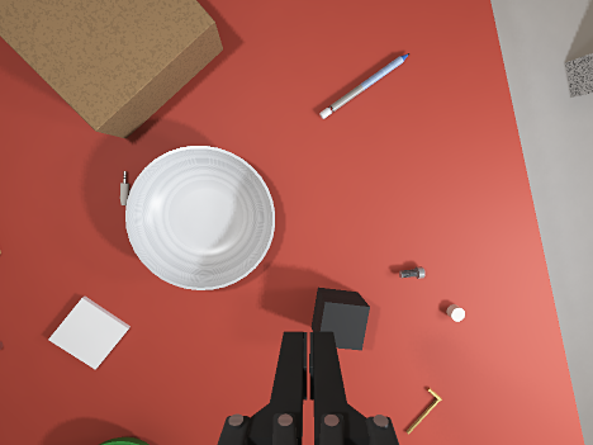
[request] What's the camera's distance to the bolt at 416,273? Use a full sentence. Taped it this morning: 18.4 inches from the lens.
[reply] The camera is separated from the bolt at 416,273 by 18.4 inches.
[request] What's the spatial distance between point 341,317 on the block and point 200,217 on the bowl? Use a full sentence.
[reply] A straight line from point 341,317 on the block to point 200,217 on the bowl would be 8 inches long.
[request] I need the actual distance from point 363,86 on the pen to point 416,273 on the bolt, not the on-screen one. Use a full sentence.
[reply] Measured in 3D, the distance from point 363,86 on the pen to point 416,273 on the bolt is 9.5 inches.
